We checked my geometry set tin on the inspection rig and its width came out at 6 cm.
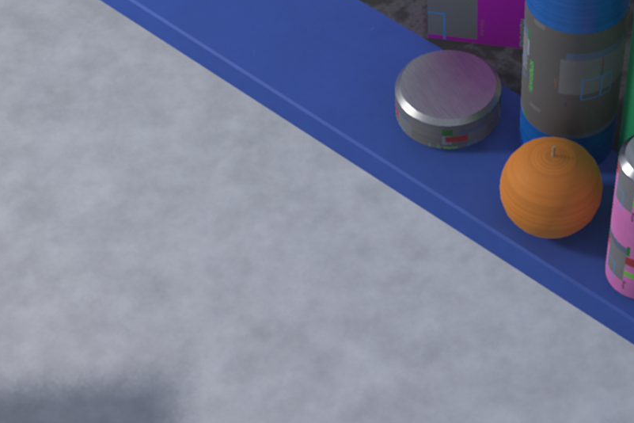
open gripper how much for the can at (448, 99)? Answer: 8 cm
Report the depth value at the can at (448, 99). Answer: 121 cm
